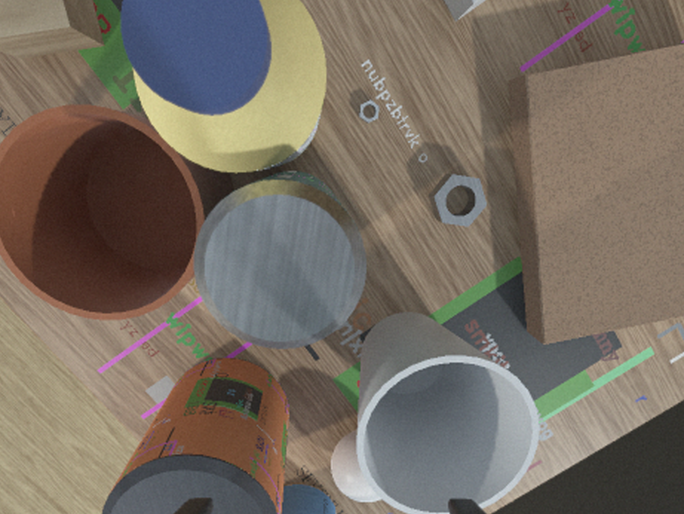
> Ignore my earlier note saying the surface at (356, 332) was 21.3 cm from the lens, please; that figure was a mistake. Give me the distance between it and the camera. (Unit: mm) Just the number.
294
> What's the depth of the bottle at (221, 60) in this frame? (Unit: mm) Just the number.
109
